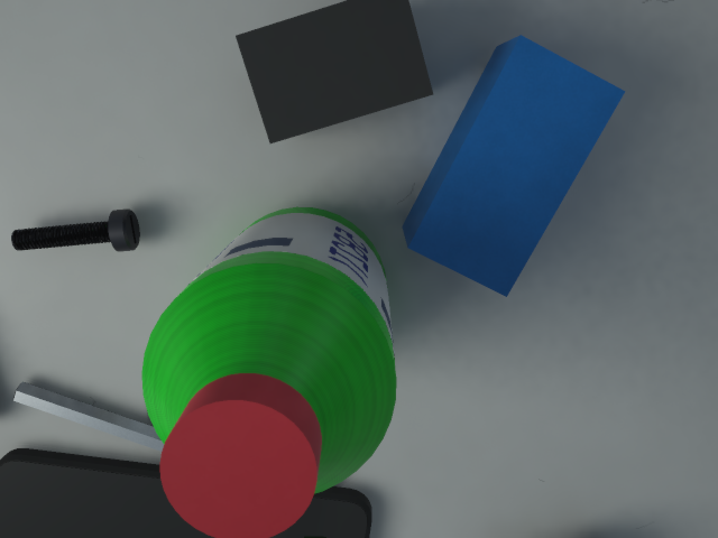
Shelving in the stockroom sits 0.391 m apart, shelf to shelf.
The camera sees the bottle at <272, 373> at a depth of 0.14 m.
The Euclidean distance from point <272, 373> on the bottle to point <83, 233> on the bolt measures 0.134 m.
